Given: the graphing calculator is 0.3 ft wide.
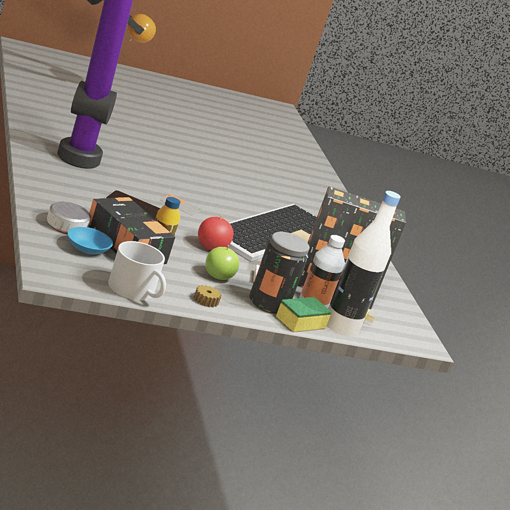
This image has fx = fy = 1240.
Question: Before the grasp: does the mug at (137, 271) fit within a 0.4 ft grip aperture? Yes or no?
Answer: yes

